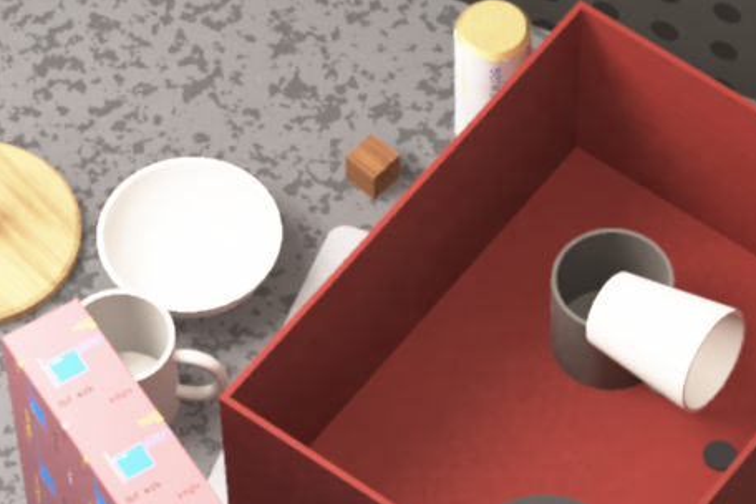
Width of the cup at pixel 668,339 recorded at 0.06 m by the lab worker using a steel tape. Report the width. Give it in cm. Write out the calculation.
Real size ≈ 6.0 cm (your figure)
Answer: 6.0 cm
